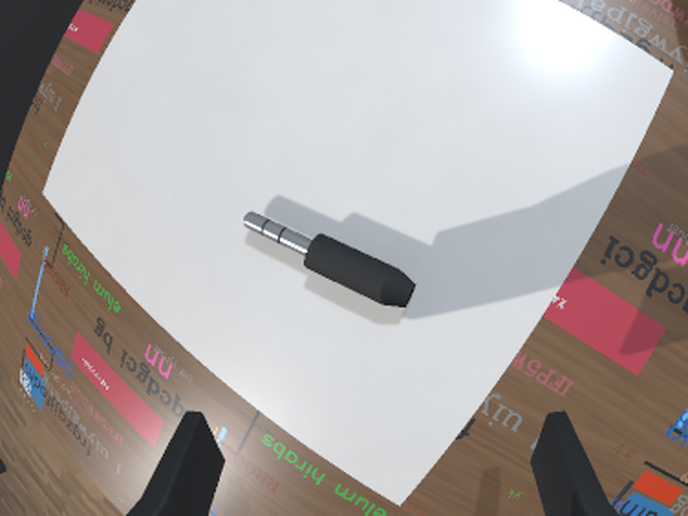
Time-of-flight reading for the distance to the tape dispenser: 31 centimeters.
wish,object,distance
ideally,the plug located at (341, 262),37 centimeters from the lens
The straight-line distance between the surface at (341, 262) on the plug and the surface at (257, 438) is 9 centimeters.
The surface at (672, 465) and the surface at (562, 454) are 9 centimeters apart.
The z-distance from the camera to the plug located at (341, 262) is 13 centimeters.
